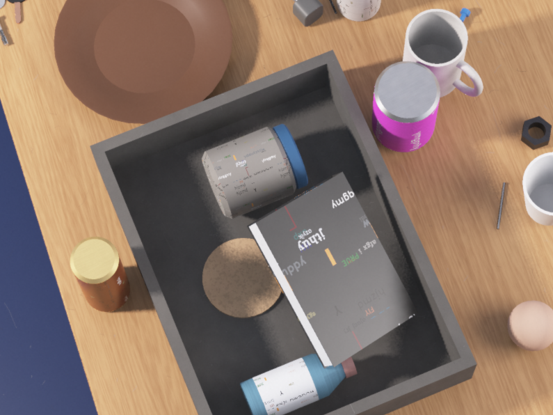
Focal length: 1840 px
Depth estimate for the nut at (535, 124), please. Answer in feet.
7.1 feet.
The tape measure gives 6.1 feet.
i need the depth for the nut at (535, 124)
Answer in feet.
6.1 feet.
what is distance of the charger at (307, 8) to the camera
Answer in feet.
6.2 feet.
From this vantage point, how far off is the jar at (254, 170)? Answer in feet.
5.9 feet.
